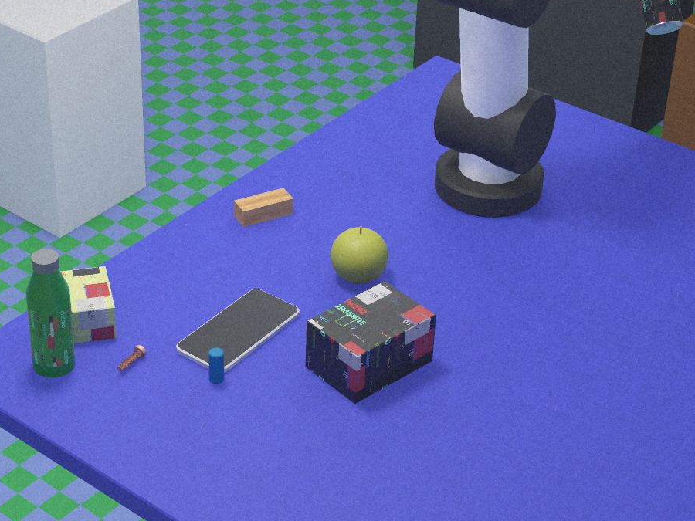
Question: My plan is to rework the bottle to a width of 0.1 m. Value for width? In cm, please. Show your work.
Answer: Distance from the camera ≈ 178.0 cm
Edge pixels: (27, 315), (71, 311)
Apparent span = √((71 − 27)² + (315 − 311)²) = 44 px
Focal length ≈ 1610 px
Physical span = distance from the camera × apparent span ÷ focal length = 178.0 × 44 ÷ 1610 = 4.9 cm
